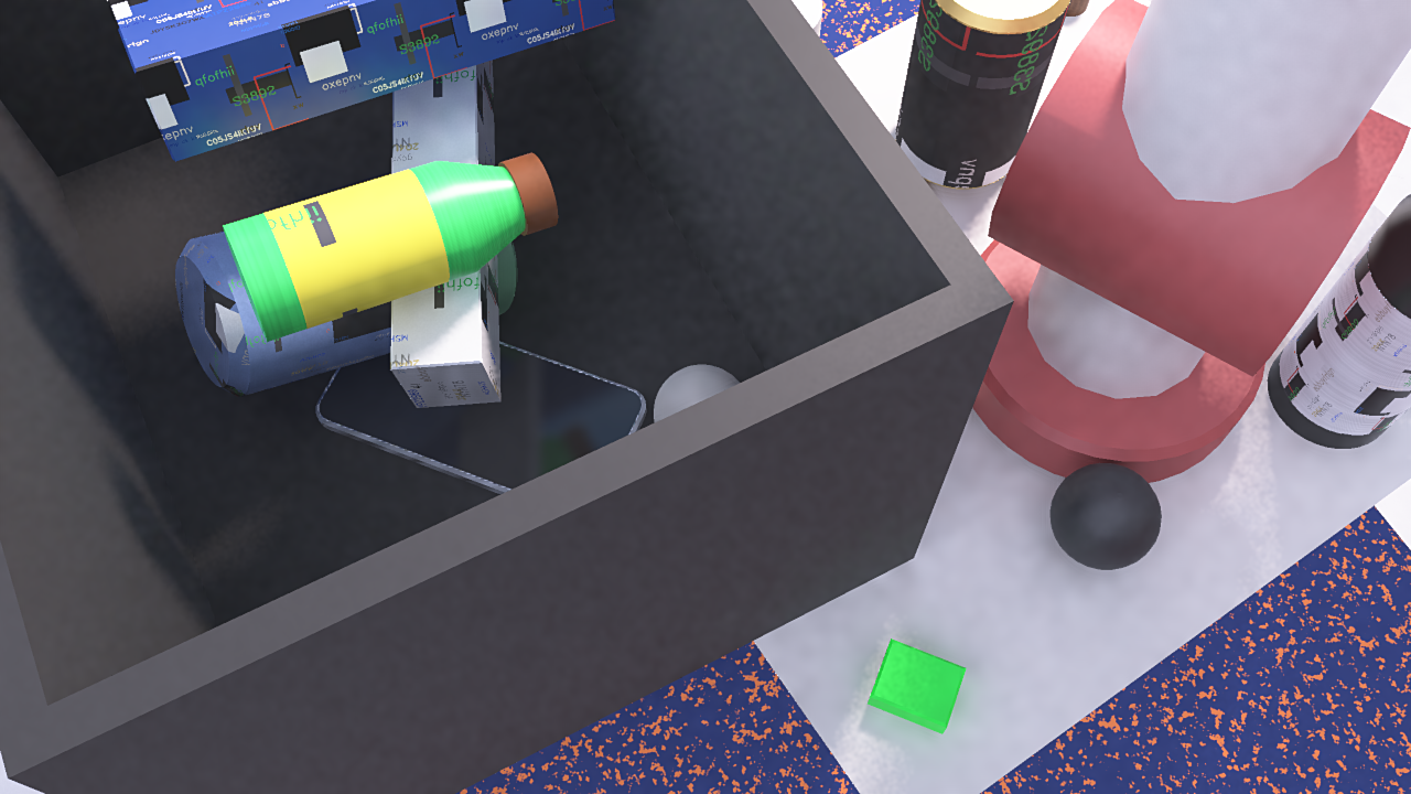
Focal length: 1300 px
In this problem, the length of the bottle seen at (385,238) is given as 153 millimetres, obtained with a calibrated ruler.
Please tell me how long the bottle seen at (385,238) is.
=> 153 millimetres.
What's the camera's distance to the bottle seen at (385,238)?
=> 605 millimetres.
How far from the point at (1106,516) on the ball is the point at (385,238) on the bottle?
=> 399 millimetres.
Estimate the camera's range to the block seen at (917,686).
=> 691 millimetres.
